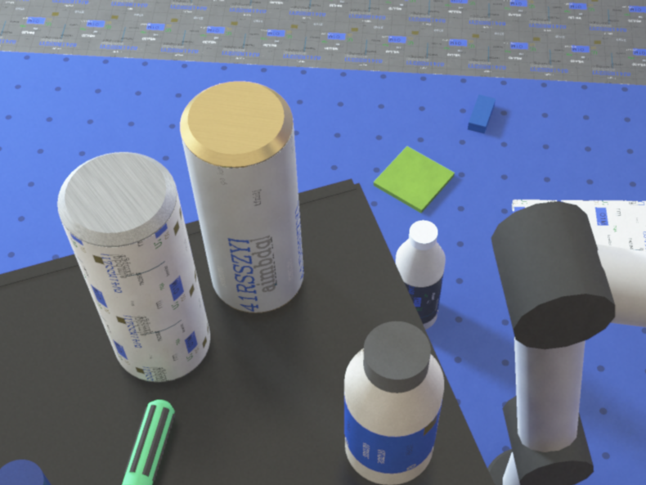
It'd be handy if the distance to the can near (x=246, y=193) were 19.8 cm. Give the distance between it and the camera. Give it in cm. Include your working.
Actual size: about 5.0 cm
Opposite edges: (196, 202), (297, 192)
Size in pixels = sqrt((297 - 196)^2 + (202 - 192)^2) = 101 px
Focal length: about 1010 px
Distance from the camera = focal length * actual size / size in pixels = 1010 * 5.0 / 101 = 50.0 cm
